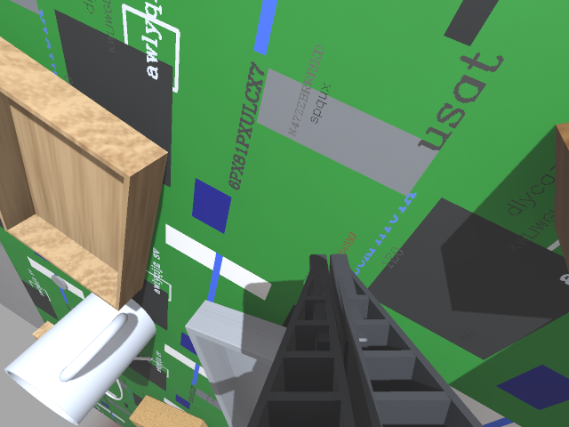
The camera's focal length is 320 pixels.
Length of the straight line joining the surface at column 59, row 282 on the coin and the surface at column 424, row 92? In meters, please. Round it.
Approx. 0.43 m
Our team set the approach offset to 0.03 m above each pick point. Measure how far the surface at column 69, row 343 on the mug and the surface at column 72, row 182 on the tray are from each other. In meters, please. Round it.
Approx. 0.14 m
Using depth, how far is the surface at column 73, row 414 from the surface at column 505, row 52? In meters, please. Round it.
Approx. 0.36 m
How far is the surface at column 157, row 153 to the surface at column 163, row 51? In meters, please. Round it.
Approx. 0.05 m
